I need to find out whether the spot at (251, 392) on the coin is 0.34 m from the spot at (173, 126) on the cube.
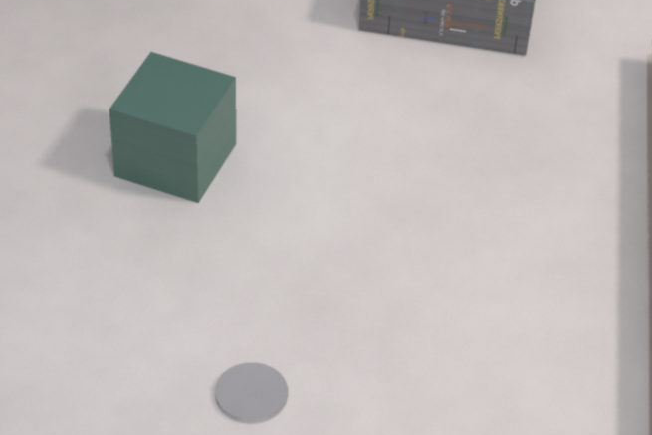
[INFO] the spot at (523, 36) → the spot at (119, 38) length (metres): 0.16
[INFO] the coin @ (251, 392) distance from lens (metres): 0.59
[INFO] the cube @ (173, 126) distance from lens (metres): 0.63
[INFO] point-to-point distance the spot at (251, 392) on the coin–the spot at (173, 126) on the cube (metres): 0.1
